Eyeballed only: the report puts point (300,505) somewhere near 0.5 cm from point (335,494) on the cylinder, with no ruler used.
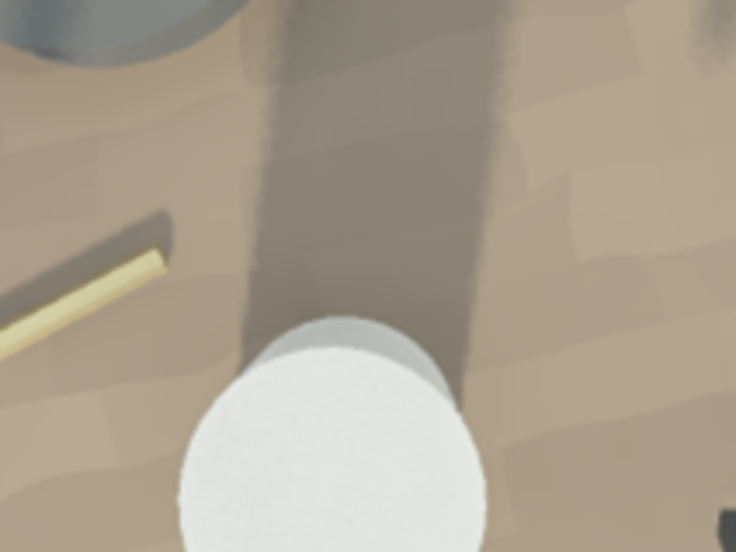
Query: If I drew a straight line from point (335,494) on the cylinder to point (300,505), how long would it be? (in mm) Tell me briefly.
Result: 4 millimeters or so.
